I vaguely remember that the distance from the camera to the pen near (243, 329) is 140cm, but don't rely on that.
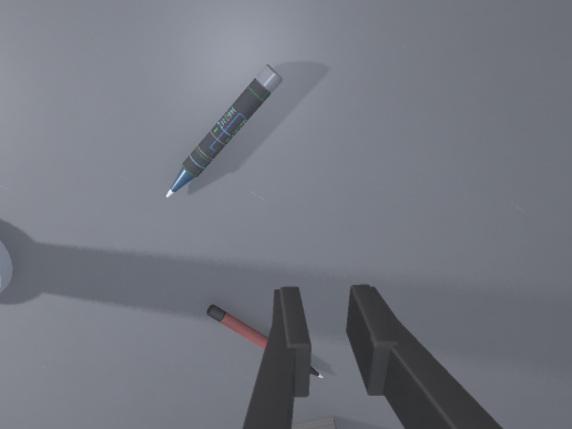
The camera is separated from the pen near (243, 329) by 33.7cm.
